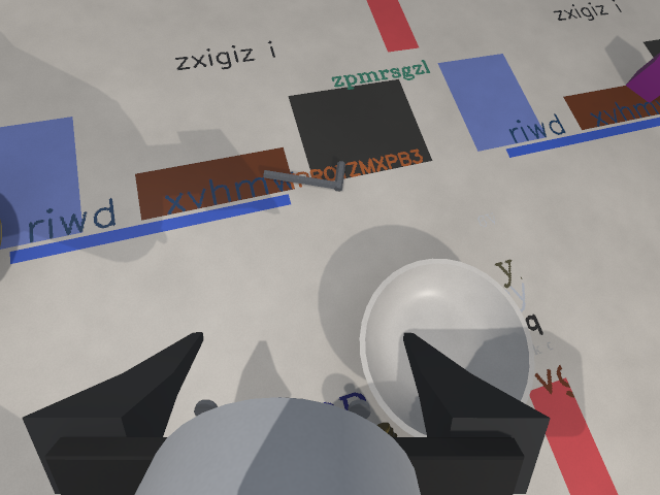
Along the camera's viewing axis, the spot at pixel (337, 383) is 7.4 inches out.
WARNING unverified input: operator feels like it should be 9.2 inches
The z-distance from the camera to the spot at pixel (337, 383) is 7.4 inches.
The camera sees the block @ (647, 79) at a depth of 10.7 inches.
